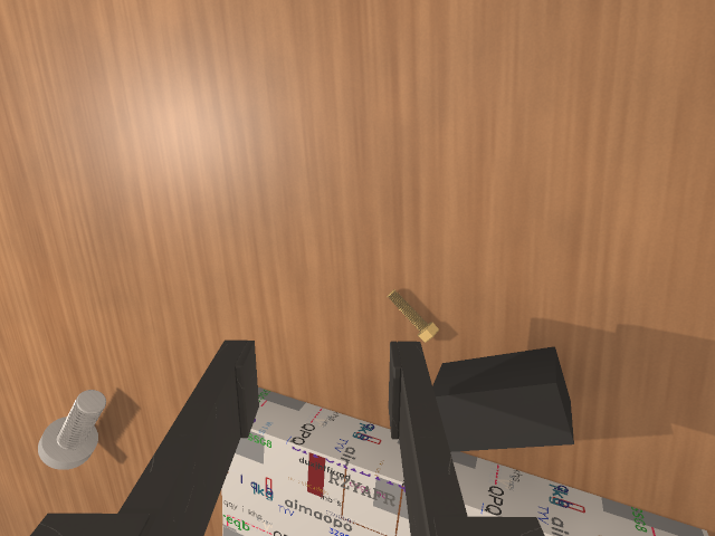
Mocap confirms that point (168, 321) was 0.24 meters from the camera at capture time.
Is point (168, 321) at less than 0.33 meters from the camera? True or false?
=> true
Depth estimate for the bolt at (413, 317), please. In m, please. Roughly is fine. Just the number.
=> 0.18
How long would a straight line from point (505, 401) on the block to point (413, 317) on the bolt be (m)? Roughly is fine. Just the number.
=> 0.05
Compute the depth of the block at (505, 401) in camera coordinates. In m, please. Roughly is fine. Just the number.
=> 0.15
